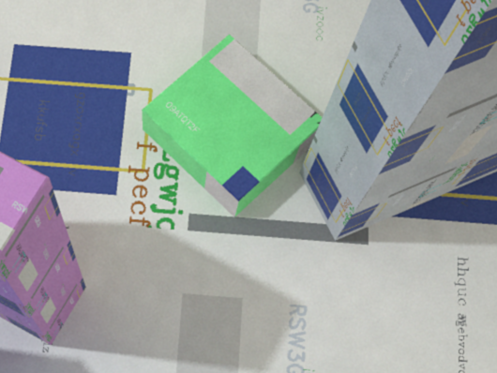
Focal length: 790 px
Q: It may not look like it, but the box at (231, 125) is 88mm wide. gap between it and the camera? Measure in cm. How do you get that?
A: True span ≈ 8.8 cm, as given
Edges: (181, 75), (283, 172)
Span in the image = √((283 − 181)² + (172 − 75)²) = 141 px
Distance = focal length × true span / span in the image = 790 × 8.8 / 141 = 49.3 cm
